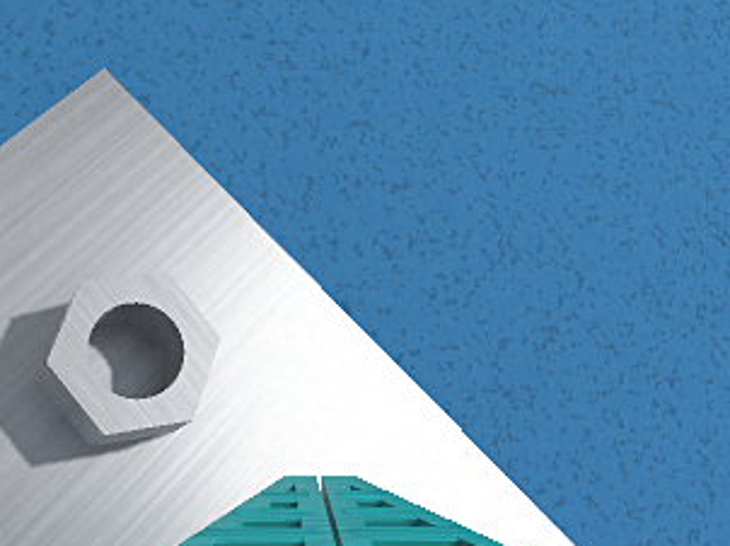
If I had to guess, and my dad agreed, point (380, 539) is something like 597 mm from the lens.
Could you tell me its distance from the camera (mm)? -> 114 mm.
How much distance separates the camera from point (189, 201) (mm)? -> 185 mm.
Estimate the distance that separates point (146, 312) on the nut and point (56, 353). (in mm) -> 18 mm.
